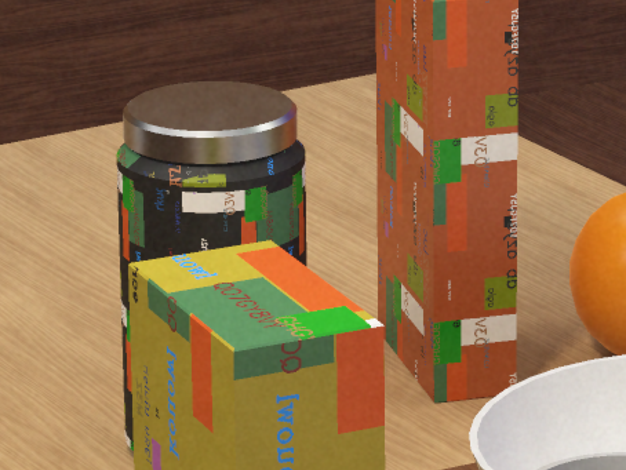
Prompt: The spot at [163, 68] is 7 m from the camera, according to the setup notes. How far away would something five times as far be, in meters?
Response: That would be 35 m.

